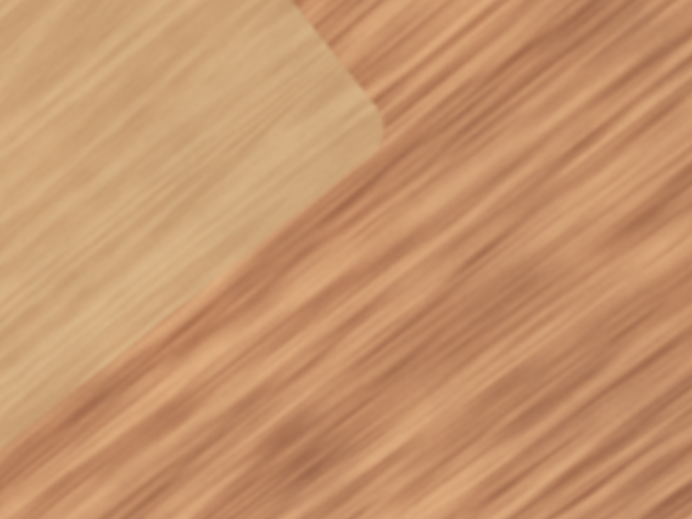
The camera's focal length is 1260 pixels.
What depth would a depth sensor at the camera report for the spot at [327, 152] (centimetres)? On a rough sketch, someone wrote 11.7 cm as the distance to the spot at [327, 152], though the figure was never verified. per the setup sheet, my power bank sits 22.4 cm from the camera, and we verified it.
34.7 cm
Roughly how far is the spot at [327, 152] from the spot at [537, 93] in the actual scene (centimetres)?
5.8 cm
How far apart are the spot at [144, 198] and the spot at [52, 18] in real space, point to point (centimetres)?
5.5 cm
